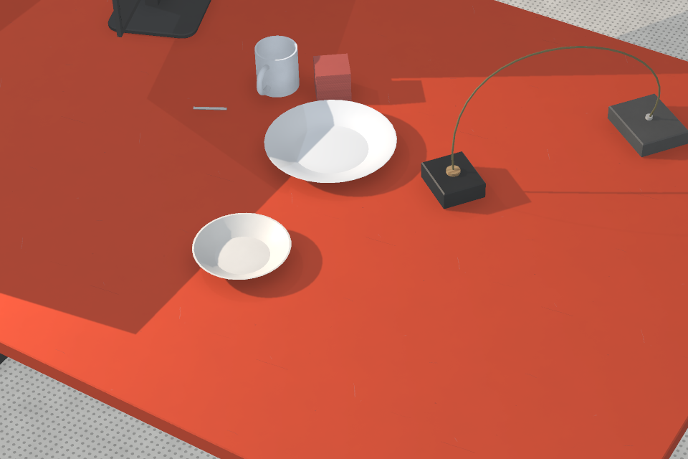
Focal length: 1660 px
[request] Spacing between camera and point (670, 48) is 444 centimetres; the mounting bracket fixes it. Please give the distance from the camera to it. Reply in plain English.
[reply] You said it's 444 centimetres.
